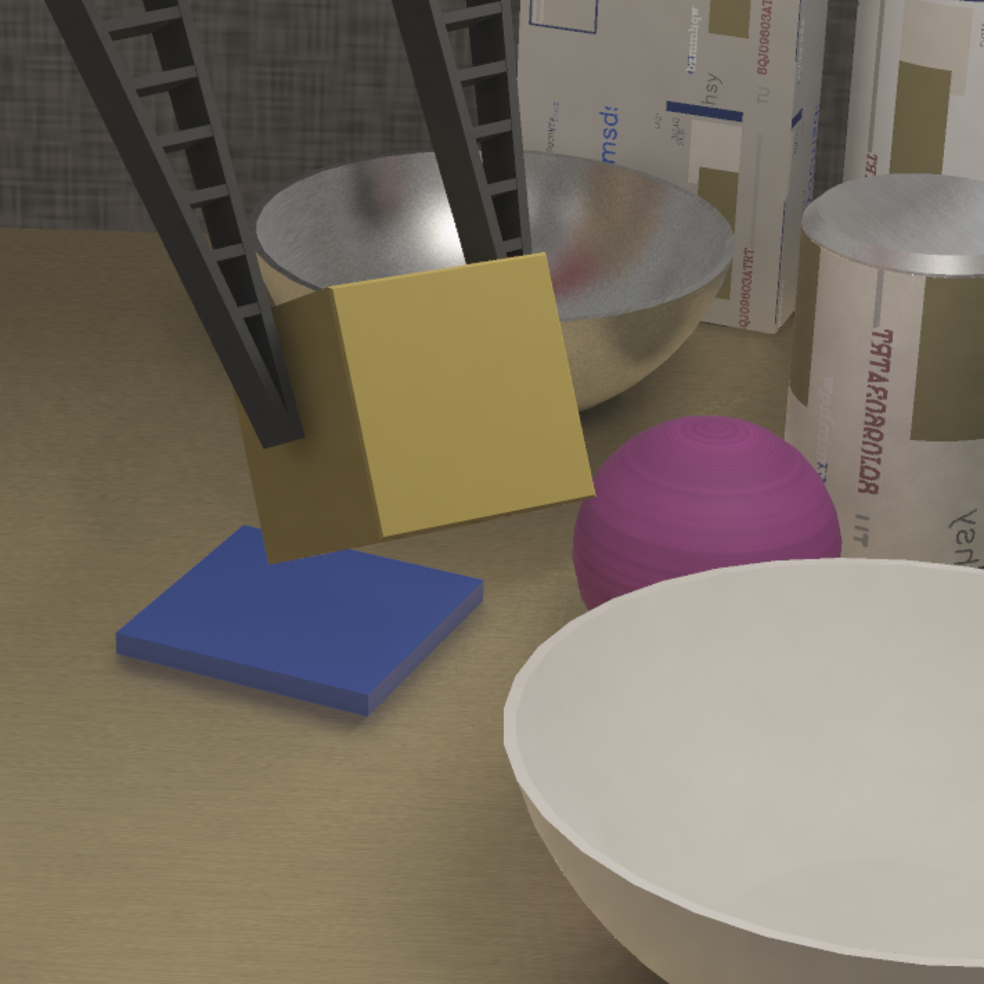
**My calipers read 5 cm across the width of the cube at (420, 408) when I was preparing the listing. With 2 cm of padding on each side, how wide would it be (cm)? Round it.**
Going by the figure you gave, it's 9 cm.

